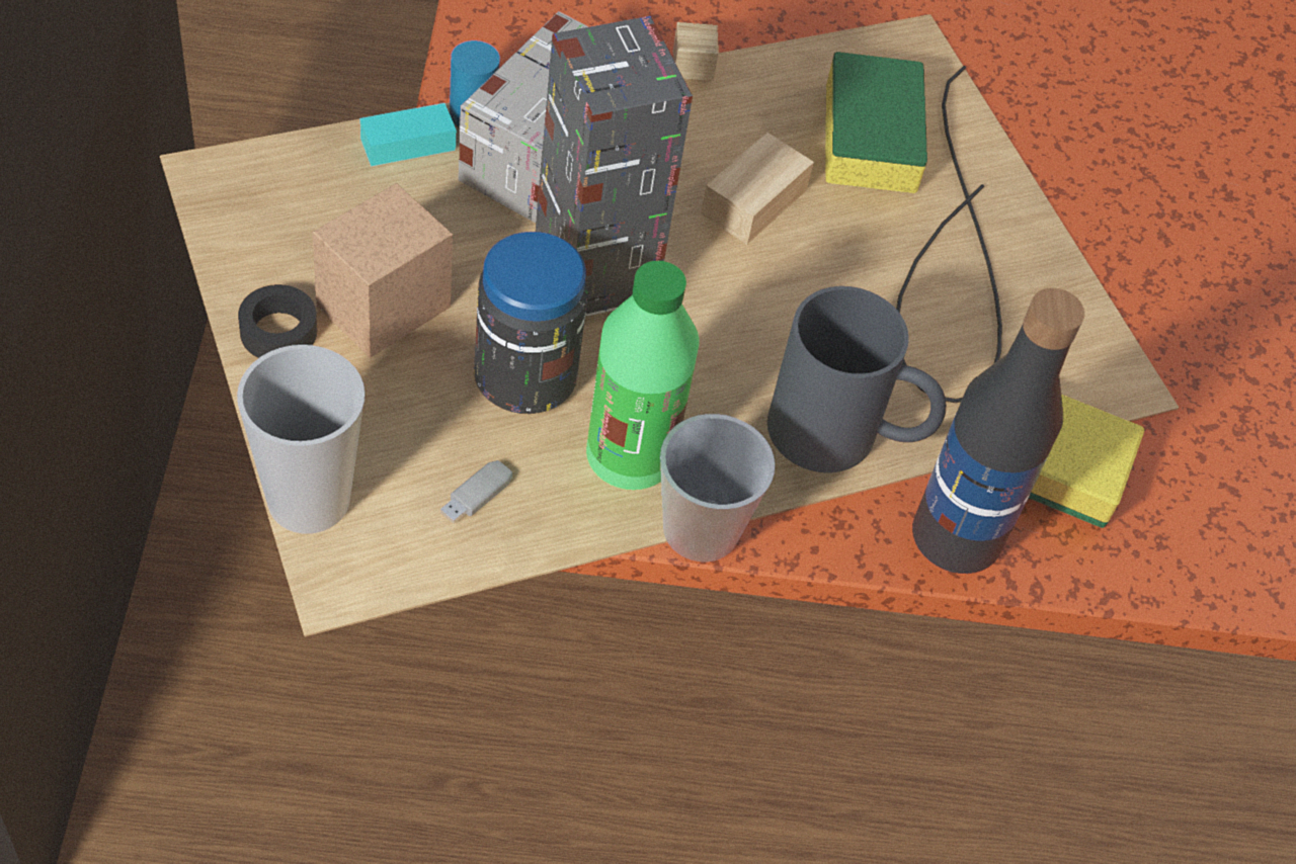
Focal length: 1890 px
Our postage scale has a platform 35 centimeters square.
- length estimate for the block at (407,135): 6.7 centimeters
